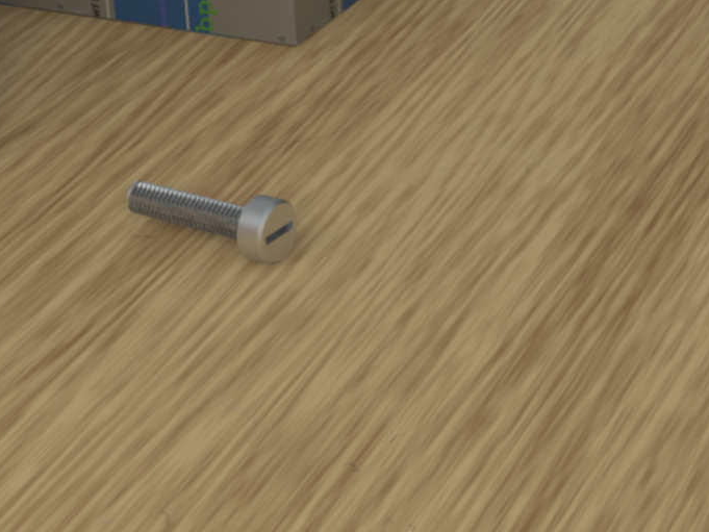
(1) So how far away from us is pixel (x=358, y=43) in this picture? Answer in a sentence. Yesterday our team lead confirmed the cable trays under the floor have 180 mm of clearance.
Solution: It's 533 mm away.
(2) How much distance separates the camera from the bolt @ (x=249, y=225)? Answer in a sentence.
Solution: It's about 437 mm away.
